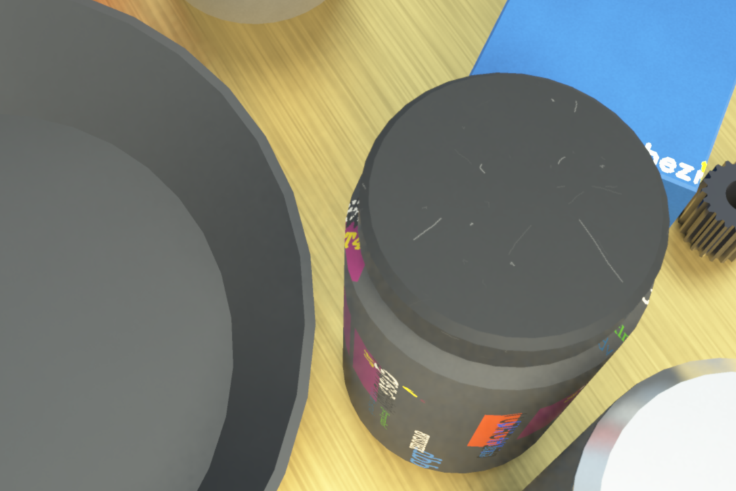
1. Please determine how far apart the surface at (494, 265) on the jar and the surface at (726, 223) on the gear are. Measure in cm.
about 14.4 centimetres
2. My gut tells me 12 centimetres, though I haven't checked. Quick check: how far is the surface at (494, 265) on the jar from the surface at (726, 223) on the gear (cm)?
about 14.4 centimetres
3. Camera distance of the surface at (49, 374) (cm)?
about 29.7 centimetres
